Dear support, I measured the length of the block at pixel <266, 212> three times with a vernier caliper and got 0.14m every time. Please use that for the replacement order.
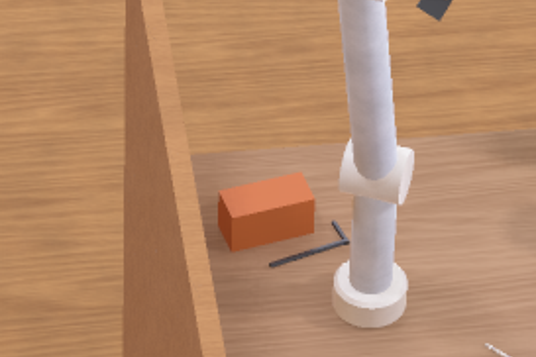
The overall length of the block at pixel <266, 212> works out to 0.14m.
